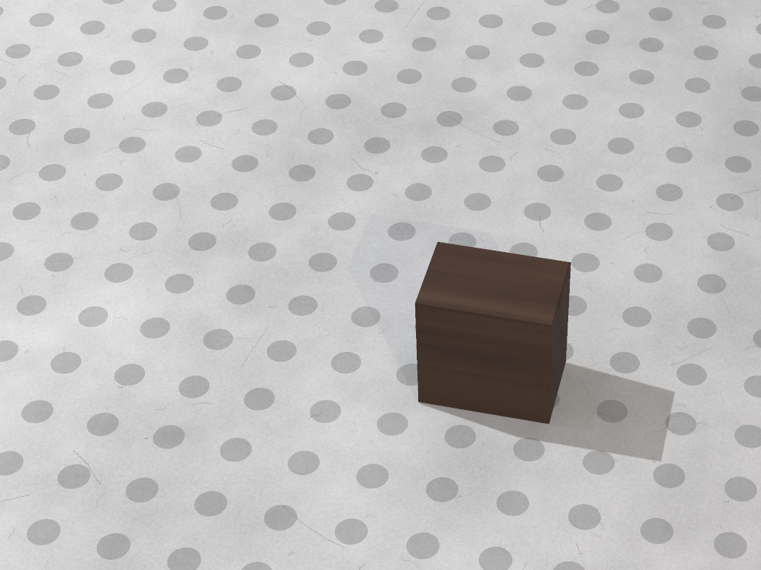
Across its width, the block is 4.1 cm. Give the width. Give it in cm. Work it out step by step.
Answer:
True span ~ 4.1 cm (your figure)
So the width is 4.1 cm.
